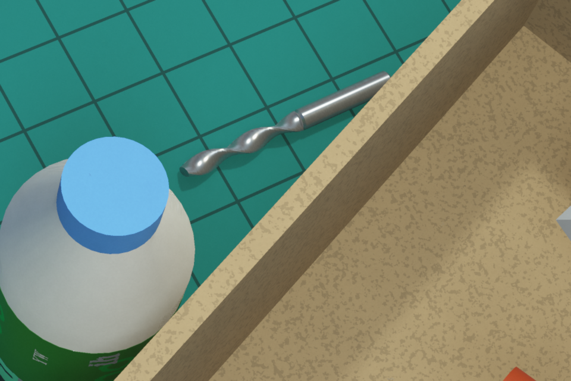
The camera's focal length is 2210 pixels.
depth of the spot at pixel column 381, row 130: 66.3 cm.
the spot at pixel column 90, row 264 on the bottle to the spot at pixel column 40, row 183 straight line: 3.5 cm.
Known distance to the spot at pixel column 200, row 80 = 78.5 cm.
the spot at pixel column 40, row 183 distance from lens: 64.1 cm.
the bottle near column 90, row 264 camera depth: 62 cm.
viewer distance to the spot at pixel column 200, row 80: 78.5 cm.
